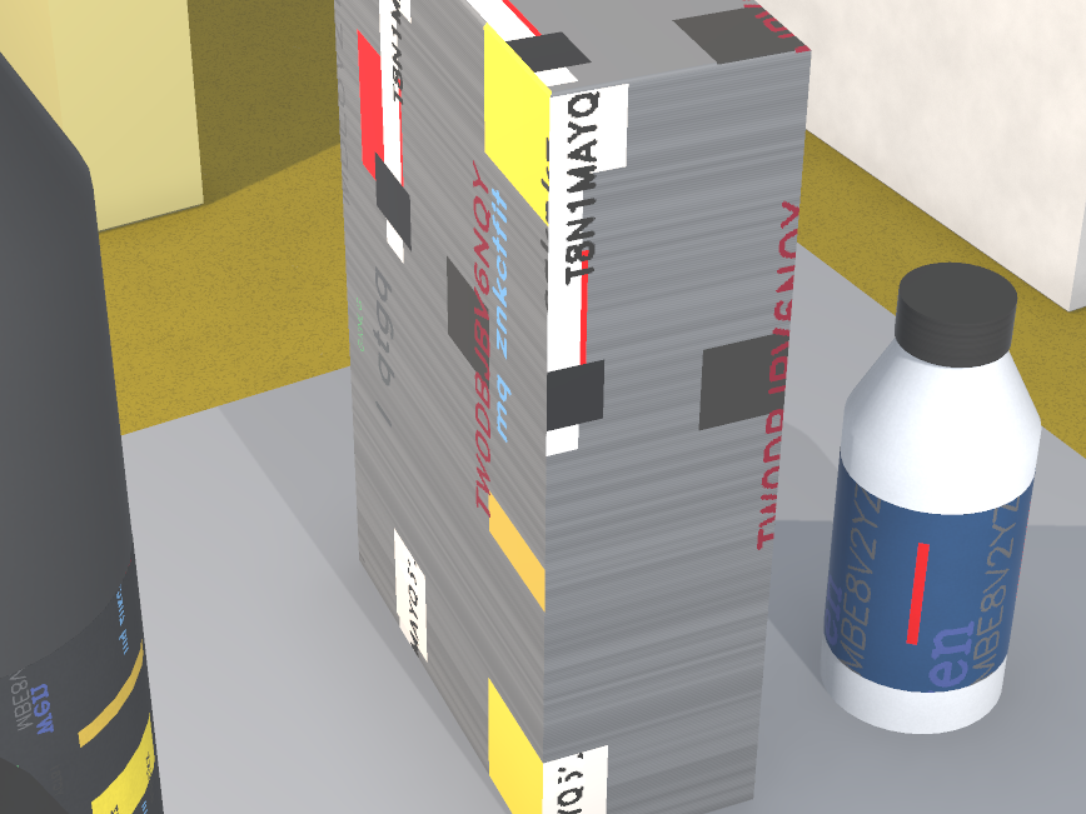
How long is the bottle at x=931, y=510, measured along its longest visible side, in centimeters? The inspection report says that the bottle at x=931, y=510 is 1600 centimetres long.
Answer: It looks closer to 13.2 centimetres, so I'd double-check that 1600 centimetres.
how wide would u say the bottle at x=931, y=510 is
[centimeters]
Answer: 5.1 centimetres
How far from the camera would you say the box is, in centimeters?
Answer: 55.2 centimetres
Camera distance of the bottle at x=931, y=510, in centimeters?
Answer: 63.7 centimetres
